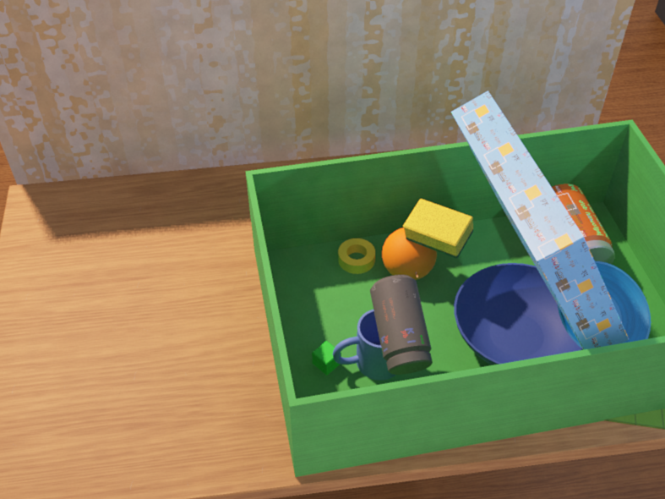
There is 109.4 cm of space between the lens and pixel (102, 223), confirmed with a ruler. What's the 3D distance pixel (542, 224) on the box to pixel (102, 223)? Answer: It comes to 61.4 cm.
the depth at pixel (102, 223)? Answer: The depth is 109.4 cm.
